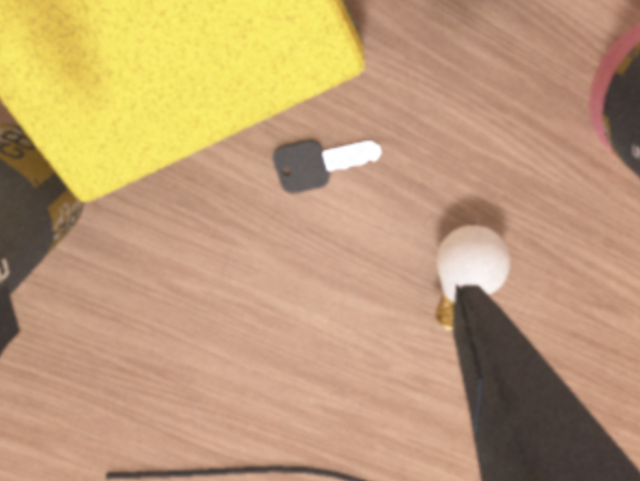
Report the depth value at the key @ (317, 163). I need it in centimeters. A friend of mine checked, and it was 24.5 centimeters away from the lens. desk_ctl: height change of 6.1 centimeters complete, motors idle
24.5 centimeters.

